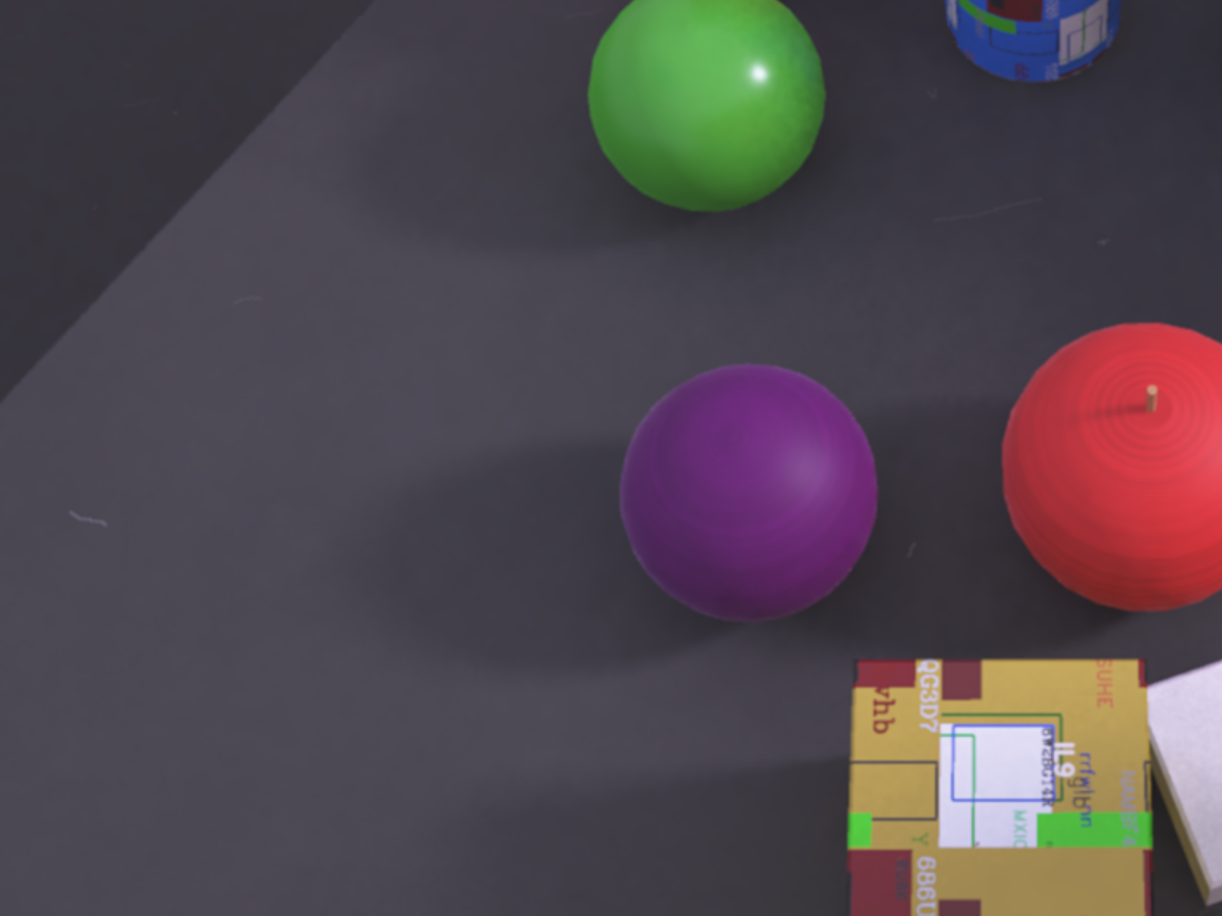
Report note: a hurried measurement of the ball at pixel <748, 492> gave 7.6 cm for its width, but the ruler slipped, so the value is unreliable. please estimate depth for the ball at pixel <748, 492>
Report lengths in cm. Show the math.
Actual span ≈ 6.4 cm
Opposite edges: (628, 532), (870, 452)
Span in pixels = √((870 - 628)² + (532 - 452)²) = 255 px
Focal length ≈ 2520 px
Depth = focal length · actual span / span in pixels = 2520 · 6.4 / 255 = 63.2 cm
